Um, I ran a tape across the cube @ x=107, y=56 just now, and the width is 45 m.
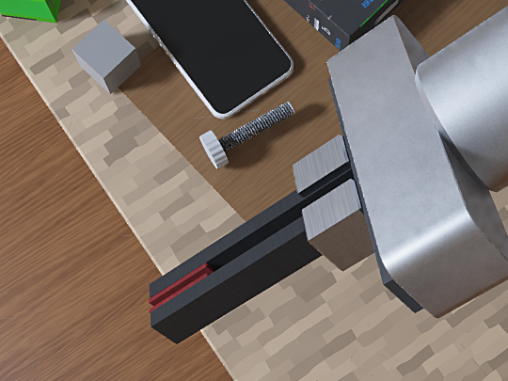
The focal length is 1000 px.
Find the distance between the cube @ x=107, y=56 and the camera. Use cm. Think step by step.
45 m can't be right, so I'll go by the picture.
True size ≈ 4.5 cm
Edge pixels: (86, 35), (127, 76)
Apparent size = √((127 − 86)² + (76 − 35)²) = 58 px
Distance from the camera = focal length × true size ÷ apparent size = 1000 × 4.5 ÷ 58 = 77.6 cm
